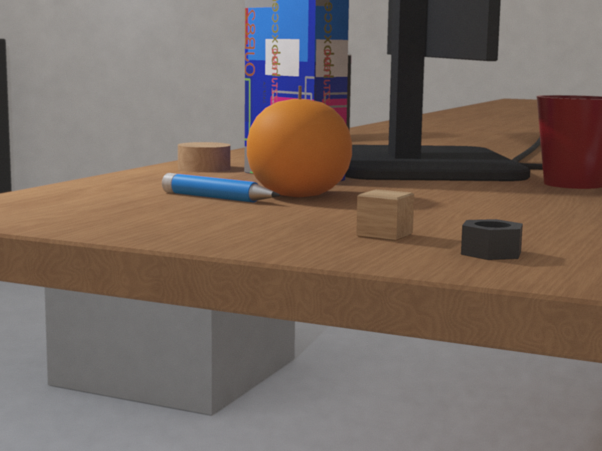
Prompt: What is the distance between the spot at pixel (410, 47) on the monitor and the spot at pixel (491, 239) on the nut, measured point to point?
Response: I get 422 mm.

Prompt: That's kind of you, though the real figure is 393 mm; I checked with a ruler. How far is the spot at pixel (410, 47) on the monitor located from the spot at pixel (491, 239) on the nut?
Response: I get 393 mm.

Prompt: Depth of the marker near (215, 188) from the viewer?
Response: Depth: 685 mm.

